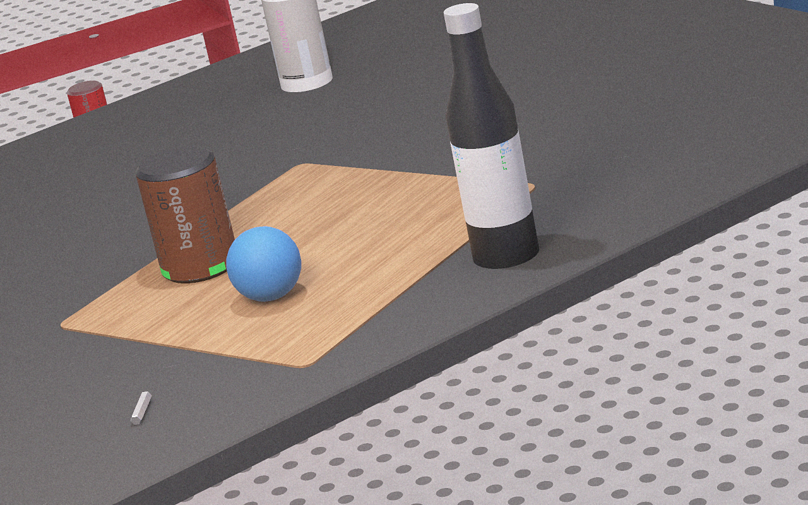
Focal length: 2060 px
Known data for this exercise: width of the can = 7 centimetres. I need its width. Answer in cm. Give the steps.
Physical size ≈ 7.0 cm (from the question)
There's nothing to calculate: the width is 7.0 cm.
